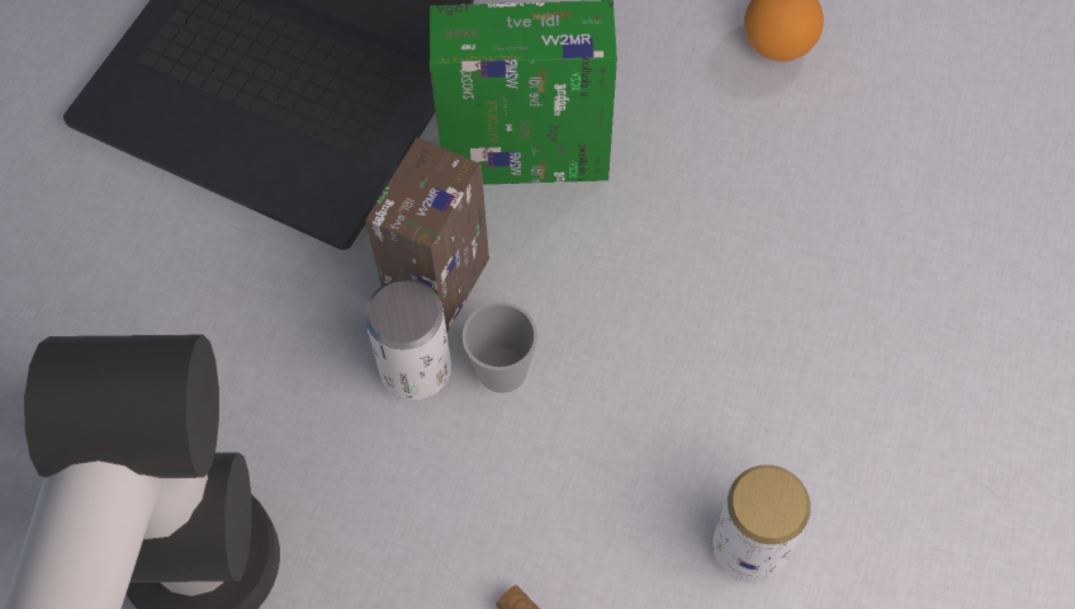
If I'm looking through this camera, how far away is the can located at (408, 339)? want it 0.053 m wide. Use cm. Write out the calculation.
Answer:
Actual size ≈ 6.3 cm
Endpoints: (373, 349), (445, 329)
Size in pixels = √((445 - 373)² + (349 - 329)²) = 75 px
Focal length ≈ 1440 px
Distance = focal length · actual size / size in pixels = 1440 · 6.3 / 75 = 121.0 cm
